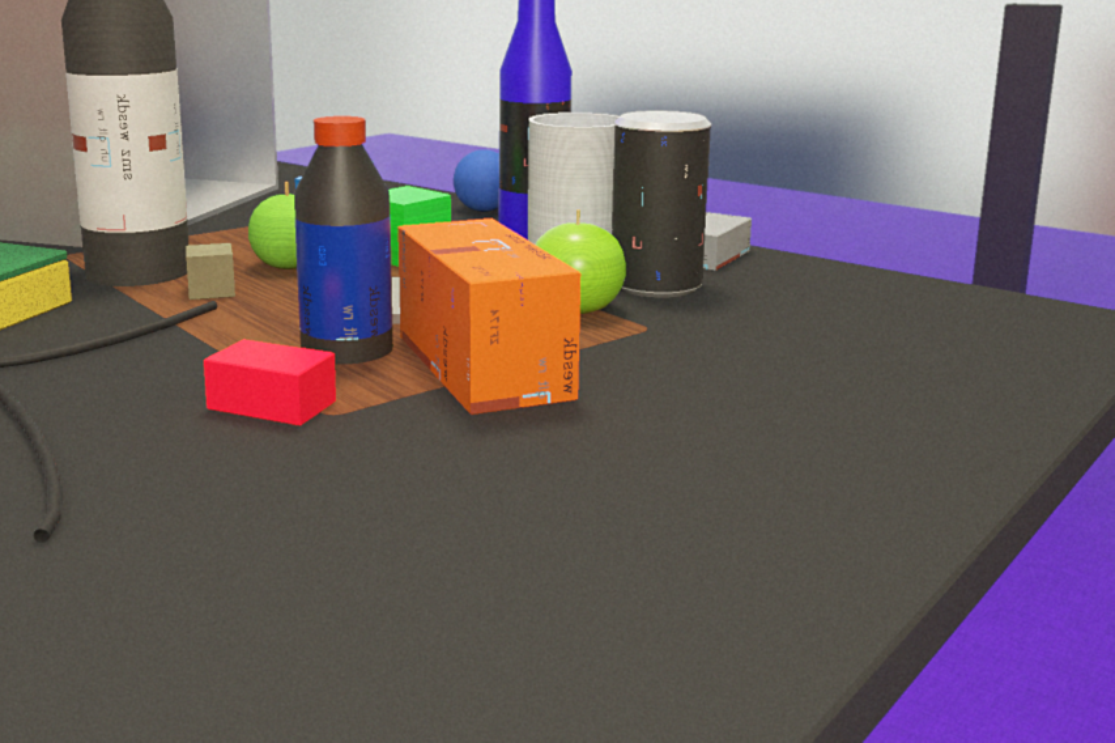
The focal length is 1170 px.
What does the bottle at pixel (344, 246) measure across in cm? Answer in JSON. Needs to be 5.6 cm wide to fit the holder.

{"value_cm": 5.4}

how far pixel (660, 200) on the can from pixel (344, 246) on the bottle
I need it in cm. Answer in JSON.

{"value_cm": 23.9}

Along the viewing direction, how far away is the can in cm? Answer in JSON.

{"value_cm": 79.3}

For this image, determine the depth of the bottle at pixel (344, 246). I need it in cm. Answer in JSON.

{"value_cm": 66.5}

